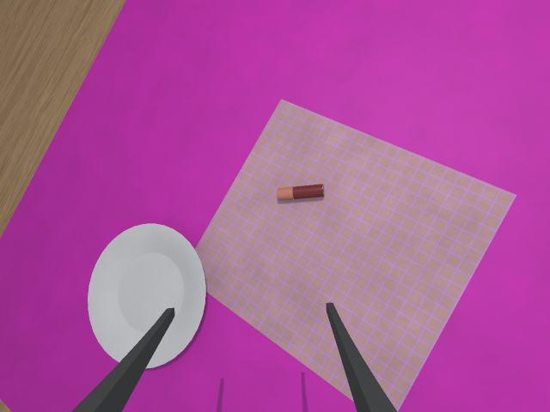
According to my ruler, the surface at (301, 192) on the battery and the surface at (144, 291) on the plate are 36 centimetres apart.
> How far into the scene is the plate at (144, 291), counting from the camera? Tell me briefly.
The camera depth at the plate at (144, 291) is 56.8 centimetres.
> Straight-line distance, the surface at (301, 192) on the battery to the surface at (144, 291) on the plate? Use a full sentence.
Between the surface at (301, 192) on the battery and the surface at (144, 291) on the plate, the distance is 36 centimetres.
